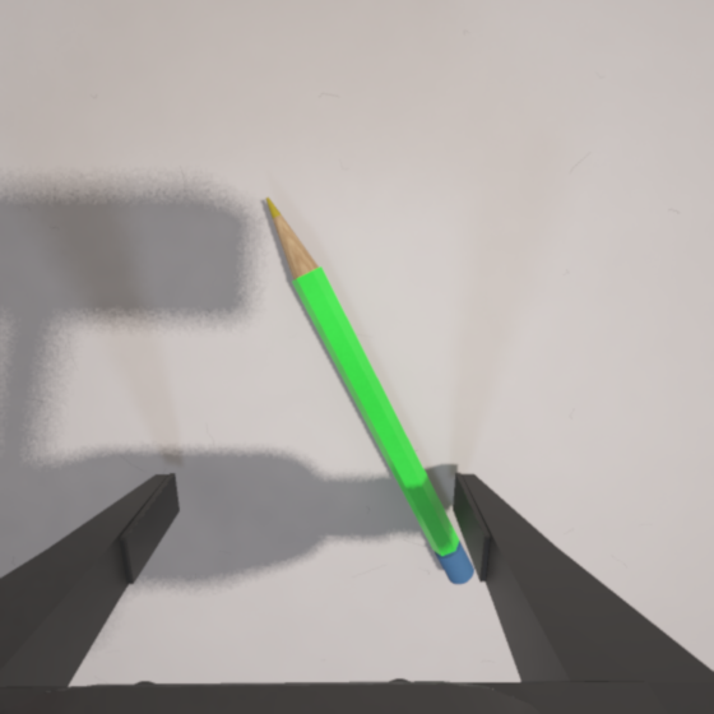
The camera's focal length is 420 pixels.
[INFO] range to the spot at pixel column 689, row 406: 12.7cm
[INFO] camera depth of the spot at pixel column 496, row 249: 11.6cm
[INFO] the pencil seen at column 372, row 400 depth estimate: 11.9cm
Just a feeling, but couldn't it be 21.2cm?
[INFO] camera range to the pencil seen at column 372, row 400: 11.9cm
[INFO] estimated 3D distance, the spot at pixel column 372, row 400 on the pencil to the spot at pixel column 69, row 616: 8cm
